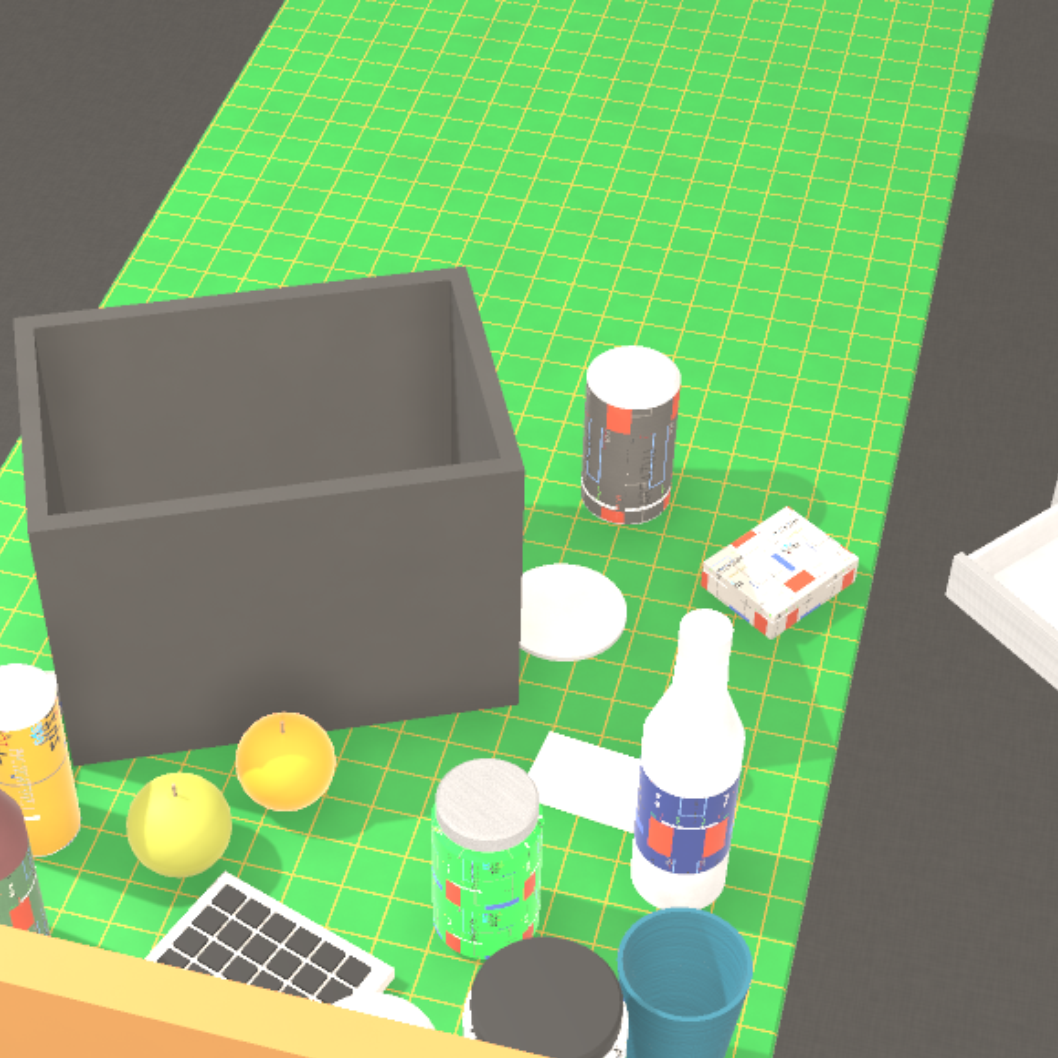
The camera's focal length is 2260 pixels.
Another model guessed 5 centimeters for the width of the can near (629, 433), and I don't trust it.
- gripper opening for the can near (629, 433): 6 centimeters
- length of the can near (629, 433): 13 centimeters
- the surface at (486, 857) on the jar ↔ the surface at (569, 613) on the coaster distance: 31 centimeters
